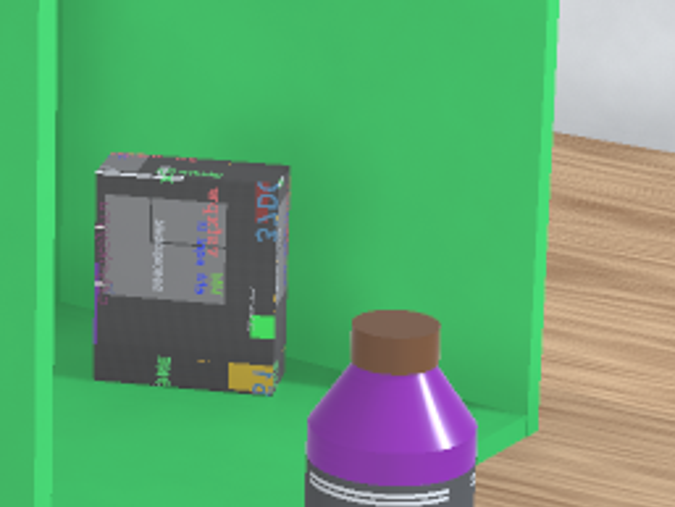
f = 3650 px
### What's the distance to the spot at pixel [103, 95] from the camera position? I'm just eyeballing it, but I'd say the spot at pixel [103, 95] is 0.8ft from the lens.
5ft

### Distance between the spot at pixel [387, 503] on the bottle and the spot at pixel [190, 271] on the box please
0.9ft

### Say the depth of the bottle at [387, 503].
4ft

